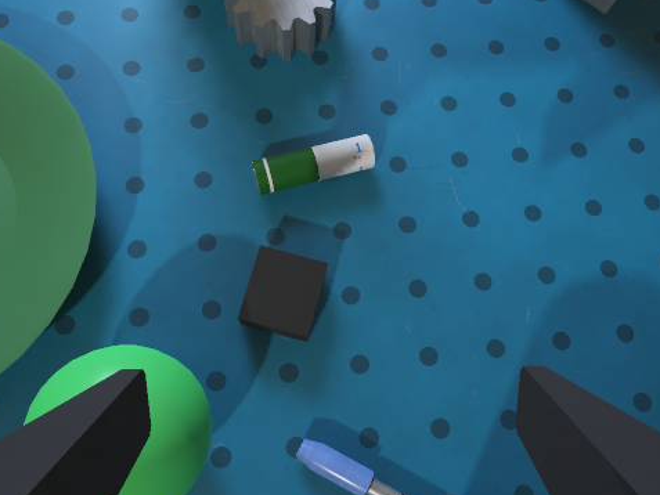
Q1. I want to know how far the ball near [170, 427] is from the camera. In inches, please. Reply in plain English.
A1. 6.1 inches.

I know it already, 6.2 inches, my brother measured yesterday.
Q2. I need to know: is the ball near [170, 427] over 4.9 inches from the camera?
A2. Yes

